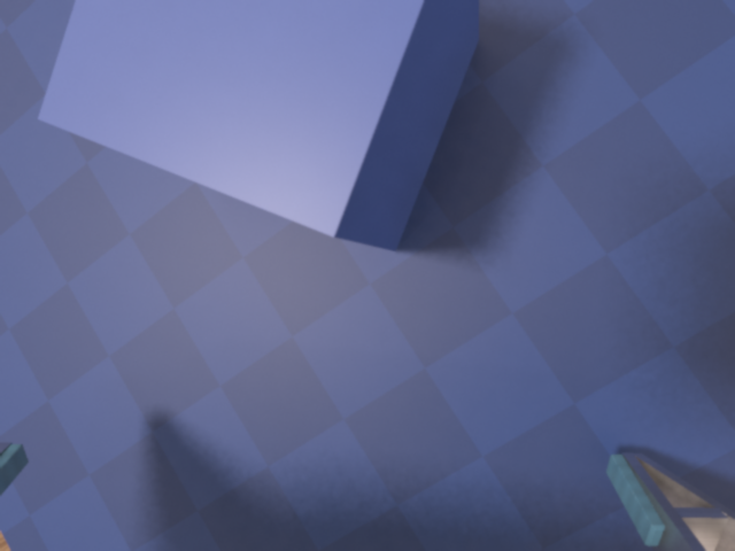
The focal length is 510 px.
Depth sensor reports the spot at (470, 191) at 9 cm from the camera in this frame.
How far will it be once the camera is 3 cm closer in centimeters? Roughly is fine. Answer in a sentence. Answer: Going by the figure you gave, it's 6 cm.
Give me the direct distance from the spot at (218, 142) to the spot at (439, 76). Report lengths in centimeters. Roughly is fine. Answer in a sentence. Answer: I get 3 cm.
